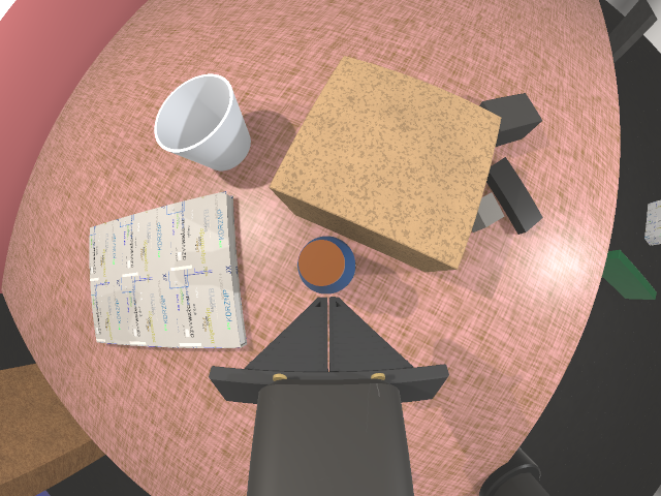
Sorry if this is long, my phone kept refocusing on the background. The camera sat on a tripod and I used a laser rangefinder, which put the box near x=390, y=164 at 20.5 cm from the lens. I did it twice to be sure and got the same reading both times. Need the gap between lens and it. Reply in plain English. Based on your figure, 20.5 cm.
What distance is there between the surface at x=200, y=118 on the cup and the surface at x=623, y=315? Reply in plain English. 222 cm
